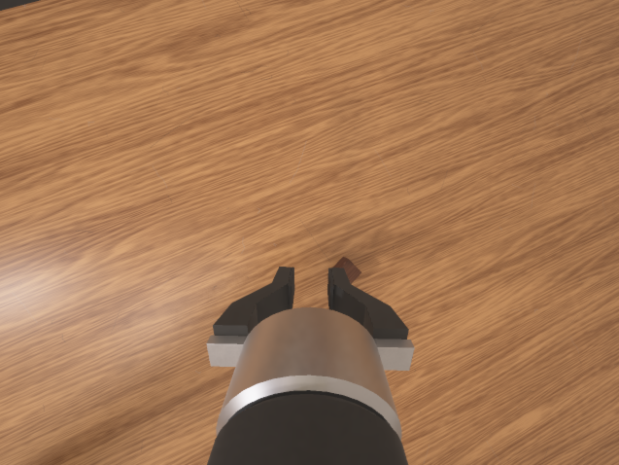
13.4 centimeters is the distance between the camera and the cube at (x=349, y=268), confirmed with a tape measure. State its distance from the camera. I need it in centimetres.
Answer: 13.4 cm
